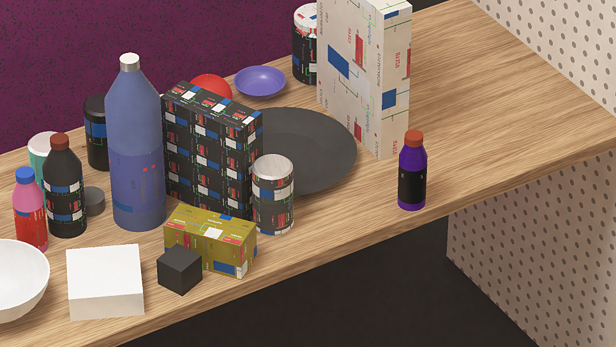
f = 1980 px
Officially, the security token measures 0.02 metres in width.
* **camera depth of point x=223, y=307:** 4.04 metres
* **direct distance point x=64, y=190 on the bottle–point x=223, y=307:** 0.97 metres
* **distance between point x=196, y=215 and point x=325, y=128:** 0.37 metres
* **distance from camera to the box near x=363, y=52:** 3.27 metres
